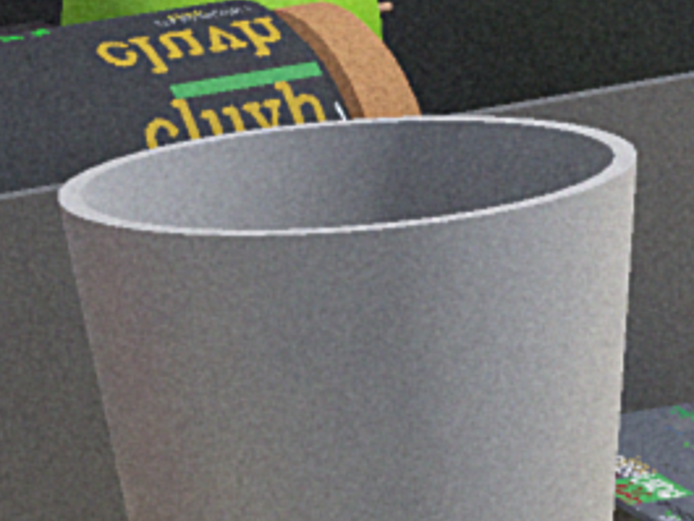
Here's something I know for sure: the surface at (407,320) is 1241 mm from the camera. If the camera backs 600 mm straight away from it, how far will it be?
1841 mm

